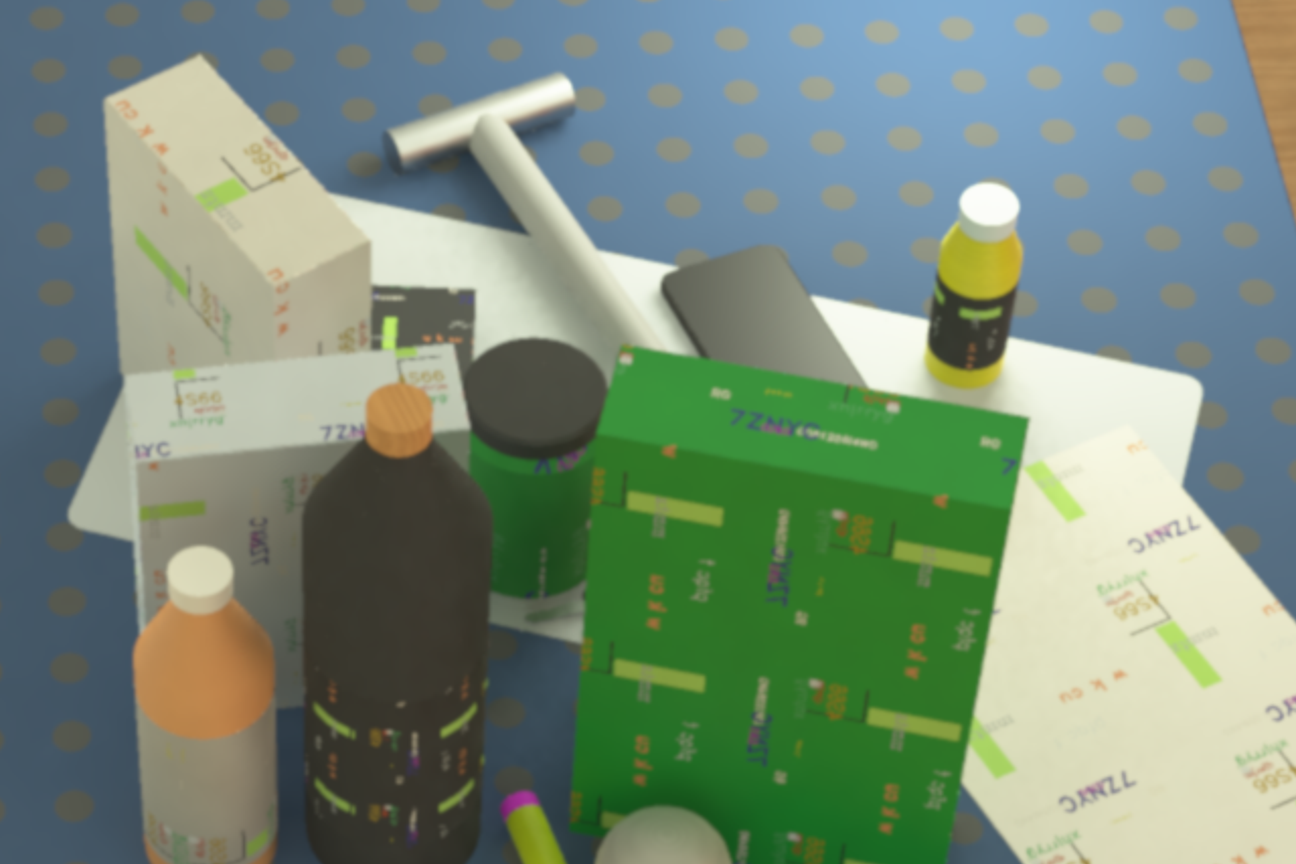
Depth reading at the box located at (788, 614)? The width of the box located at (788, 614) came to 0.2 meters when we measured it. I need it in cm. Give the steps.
True span ≈ 20.0 cm, as given
Opposite edges: (586, 586), (982, 660)
Span in pixels = √((982 − 586)² + (660 − 586)²) = 403 px
Focal length ≈ 4240 px
Distance from the camera = focal length × true span / span in pixels = 4240 × 20.0 / 403 = 210.4 cm
